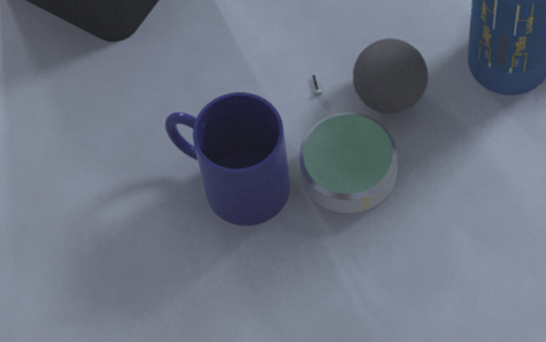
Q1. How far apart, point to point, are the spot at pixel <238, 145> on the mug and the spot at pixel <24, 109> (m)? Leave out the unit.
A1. 0.2

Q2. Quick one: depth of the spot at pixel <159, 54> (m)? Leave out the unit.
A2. 1.5

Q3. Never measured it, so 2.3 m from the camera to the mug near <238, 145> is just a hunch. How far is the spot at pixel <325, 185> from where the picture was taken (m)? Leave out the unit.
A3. 1.39

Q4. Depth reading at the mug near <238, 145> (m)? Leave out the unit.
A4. 1.44

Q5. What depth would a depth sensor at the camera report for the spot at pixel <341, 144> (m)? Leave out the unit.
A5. 1.41

